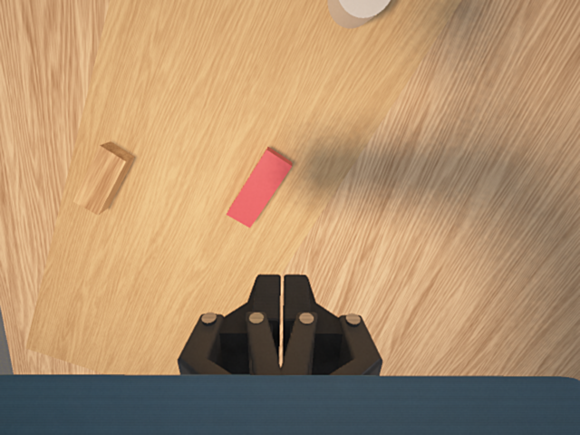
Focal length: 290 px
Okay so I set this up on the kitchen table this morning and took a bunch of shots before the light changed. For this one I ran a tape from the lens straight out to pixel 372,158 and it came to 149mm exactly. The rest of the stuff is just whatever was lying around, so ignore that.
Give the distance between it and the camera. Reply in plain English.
149mm from the camera.
